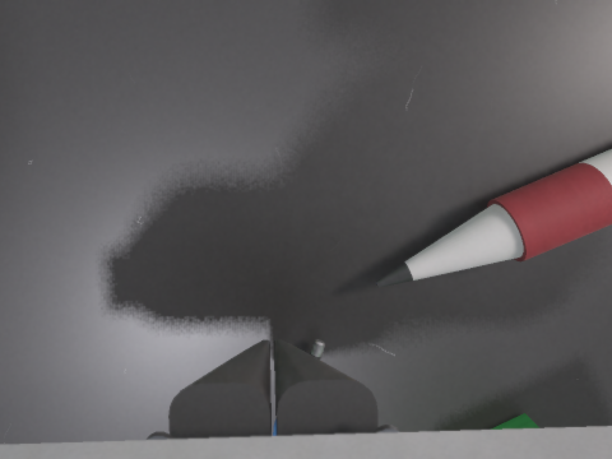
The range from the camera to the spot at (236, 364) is 9.3 centimeters.
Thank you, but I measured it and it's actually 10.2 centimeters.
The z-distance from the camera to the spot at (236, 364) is 10.2 centimeters.
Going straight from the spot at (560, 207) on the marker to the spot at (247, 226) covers 9.1 centimeters.
